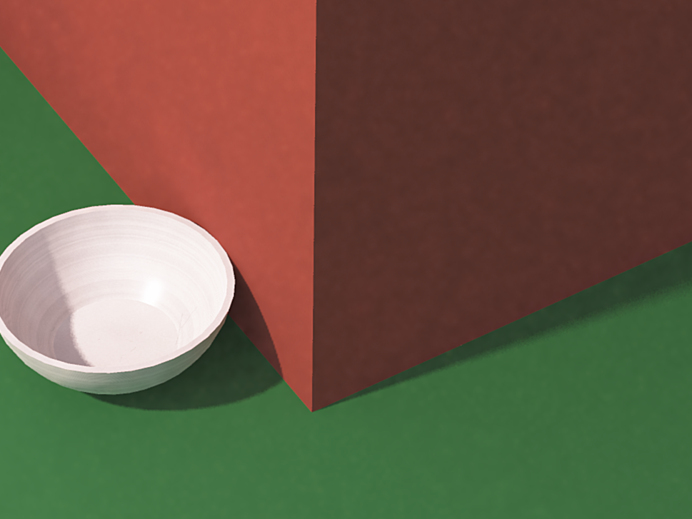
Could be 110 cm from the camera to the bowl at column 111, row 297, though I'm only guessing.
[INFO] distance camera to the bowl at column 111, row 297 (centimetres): 84
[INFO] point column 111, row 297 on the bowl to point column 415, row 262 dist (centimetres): 14
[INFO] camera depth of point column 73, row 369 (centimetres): 76
